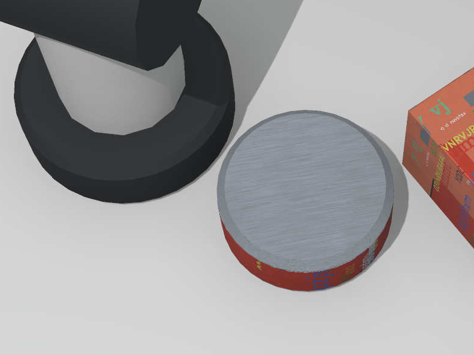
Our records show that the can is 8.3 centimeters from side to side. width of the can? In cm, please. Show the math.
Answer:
Actual size = 8.3 cm (from the question)
No estimate is needed, so the answer is 8.3 cm.
